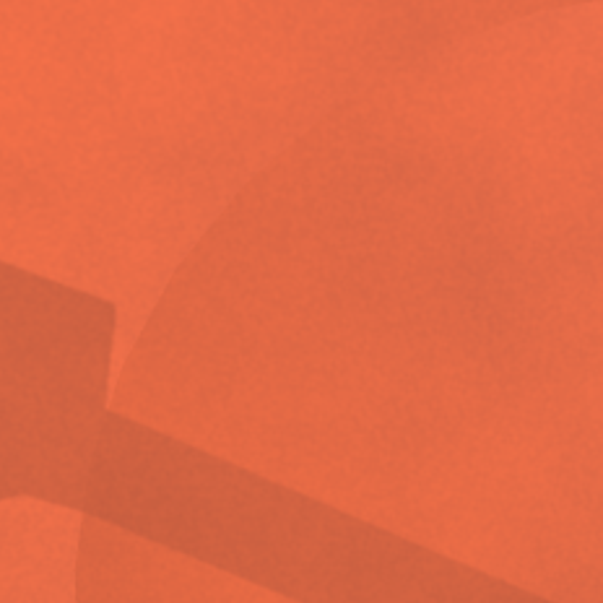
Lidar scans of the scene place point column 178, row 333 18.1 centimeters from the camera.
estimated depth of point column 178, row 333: 18.1 centimeters
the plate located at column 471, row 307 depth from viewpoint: 17.5 centimeters
